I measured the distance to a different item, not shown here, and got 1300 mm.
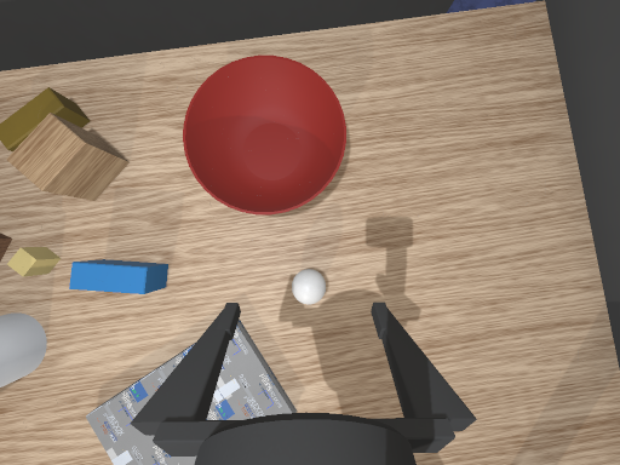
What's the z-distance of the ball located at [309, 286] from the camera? 244 mm
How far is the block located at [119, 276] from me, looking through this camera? 245 mm
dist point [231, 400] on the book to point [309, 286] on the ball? 178 mm
